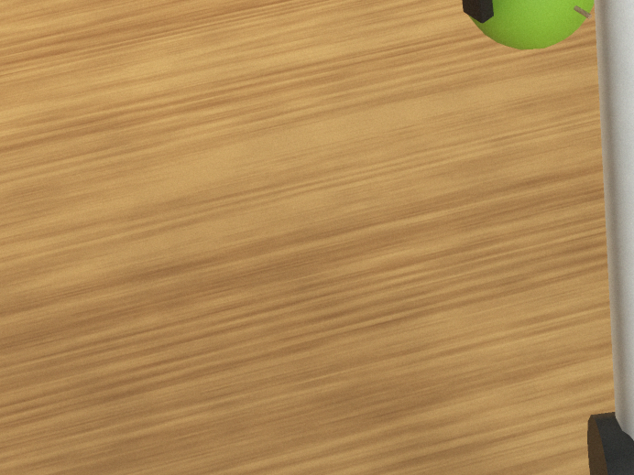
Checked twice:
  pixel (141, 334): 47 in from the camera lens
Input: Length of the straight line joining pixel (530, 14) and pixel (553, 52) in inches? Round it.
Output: 11 in
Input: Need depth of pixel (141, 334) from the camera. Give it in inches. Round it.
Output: 47 in
